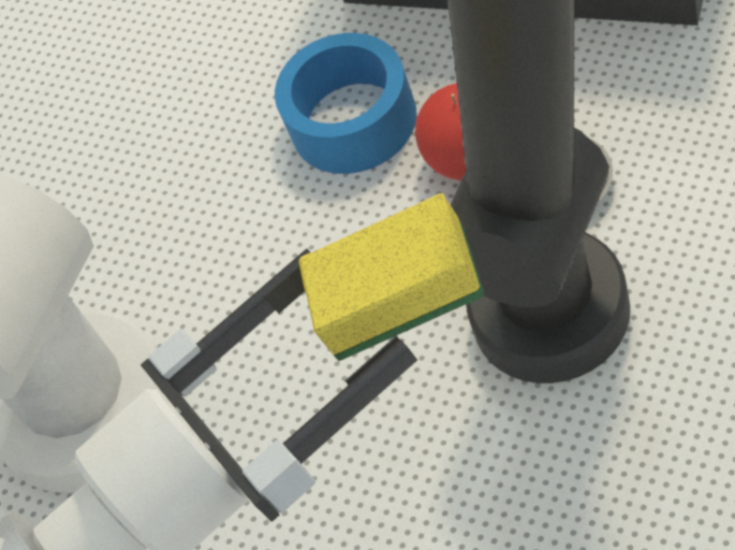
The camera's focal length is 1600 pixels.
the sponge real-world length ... 0.093 m.
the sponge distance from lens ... 0.852 m.
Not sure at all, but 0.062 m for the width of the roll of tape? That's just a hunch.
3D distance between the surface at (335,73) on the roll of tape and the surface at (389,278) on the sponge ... 0.466 m.
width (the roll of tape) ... 0.099 m.
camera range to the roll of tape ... 1.28 m.
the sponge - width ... 0.062 m.
